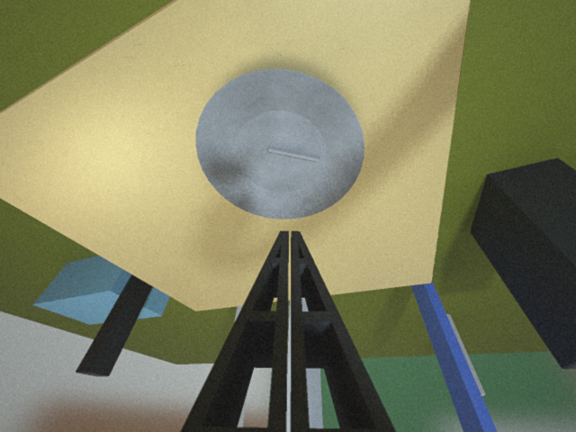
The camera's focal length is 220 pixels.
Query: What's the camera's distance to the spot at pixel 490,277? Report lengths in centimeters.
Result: 178 cm.
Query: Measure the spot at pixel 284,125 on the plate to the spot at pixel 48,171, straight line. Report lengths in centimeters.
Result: 45 cm.
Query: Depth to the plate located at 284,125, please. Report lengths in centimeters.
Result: 32.7 cm.
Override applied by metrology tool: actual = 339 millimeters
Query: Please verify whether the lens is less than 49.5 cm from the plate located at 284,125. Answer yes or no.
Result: Yes.
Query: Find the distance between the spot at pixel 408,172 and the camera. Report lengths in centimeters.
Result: 39.5 cm.
